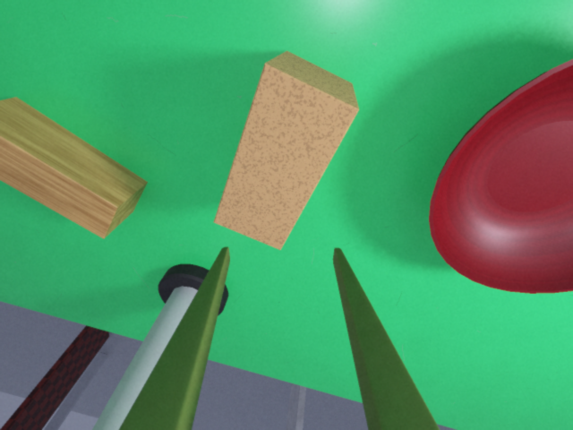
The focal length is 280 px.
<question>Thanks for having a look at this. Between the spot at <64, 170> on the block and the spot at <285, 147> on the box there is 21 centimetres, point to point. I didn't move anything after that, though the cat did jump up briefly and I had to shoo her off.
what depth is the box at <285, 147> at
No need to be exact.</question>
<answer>About 17 centimetres.</answer>
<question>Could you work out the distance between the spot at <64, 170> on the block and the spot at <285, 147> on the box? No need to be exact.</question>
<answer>21 centimetres.</answer>
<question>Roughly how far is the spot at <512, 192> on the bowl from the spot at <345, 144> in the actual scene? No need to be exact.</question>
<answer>About 15 centimetres.</answer>
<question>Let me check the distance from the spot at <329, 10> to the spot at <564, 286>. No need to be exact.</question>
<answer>About 29 centimetres.</answer>
